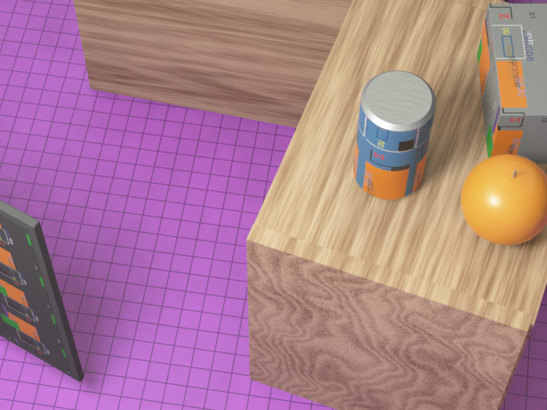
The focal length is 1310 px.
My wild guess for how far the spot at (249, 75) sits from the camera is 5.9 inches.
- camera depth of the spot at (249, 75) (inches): 62.5
